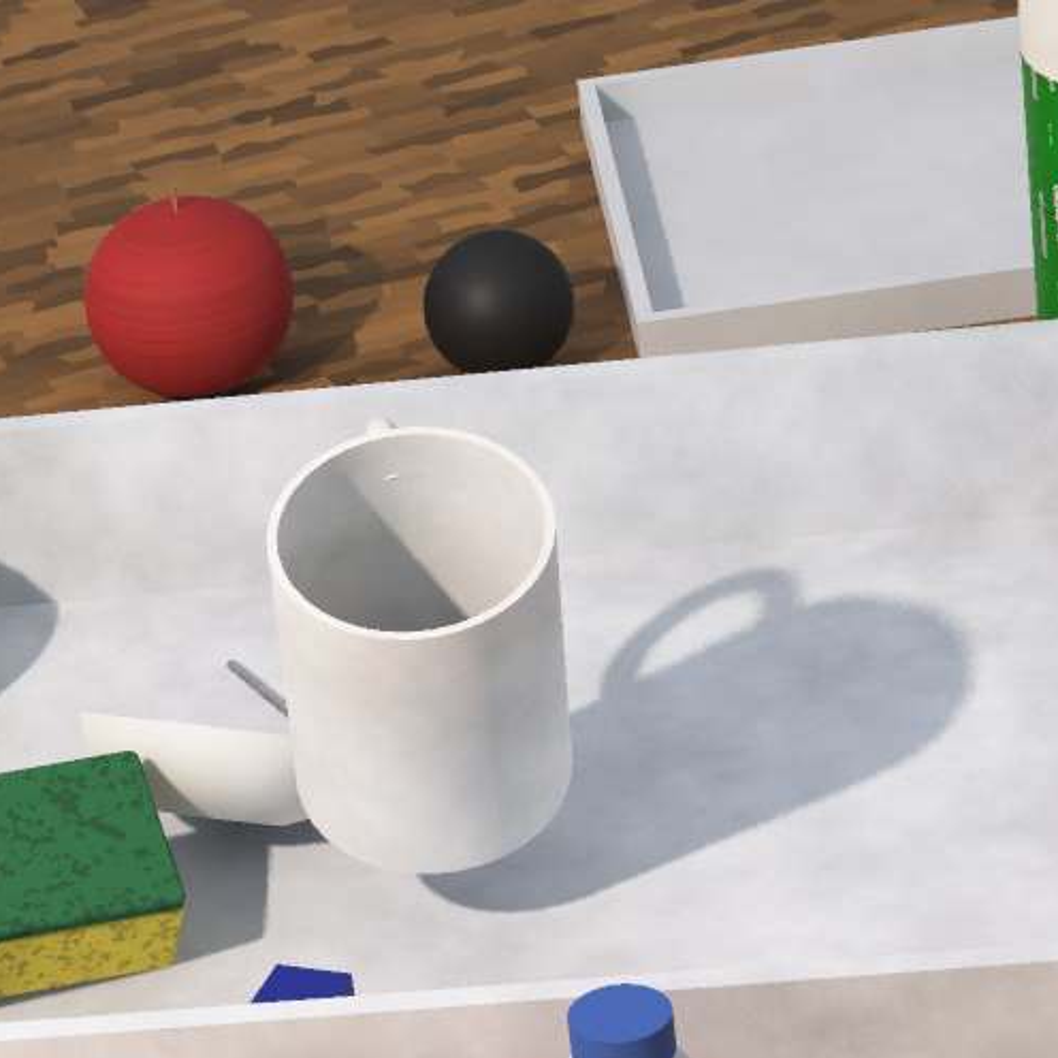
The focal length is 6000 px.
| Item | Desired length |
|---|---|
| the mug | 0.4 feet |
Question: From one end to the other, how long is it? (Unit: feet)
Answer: I make the mug about 0.5 feet.

